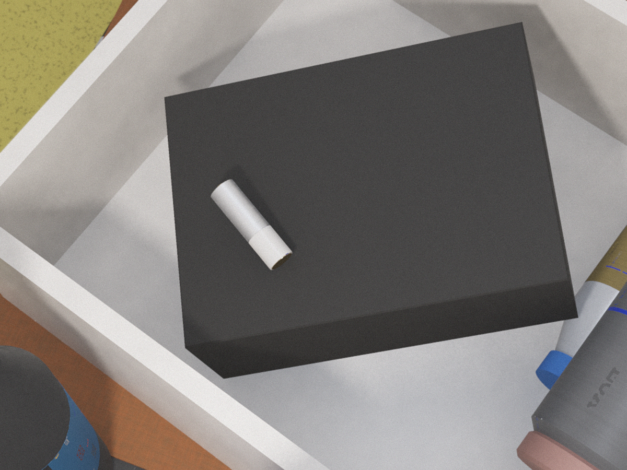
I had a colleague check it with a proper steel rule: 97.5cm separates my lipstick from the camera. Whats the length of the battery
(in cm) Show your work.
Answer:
Depth: about 73.6 cm
Edge pixels: (219, 185), (283, 263)
Apparent span = sqrt((283 - 219)^2 + (263 - 185)^2) = 101 px
Focal length: about 1450 px
Actual span = depth * apparent span / focal length = 73.6 * 101 / 1450 = 5.1 cm
